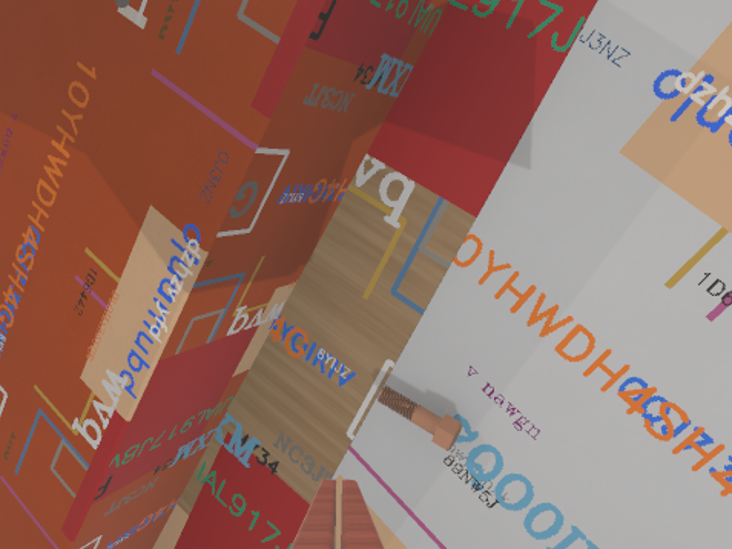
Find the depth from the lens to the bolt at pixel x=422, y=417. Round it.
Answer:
15 cm
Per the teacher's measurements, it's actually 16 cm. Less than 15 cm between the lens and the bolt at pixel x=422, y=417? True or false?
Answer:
False
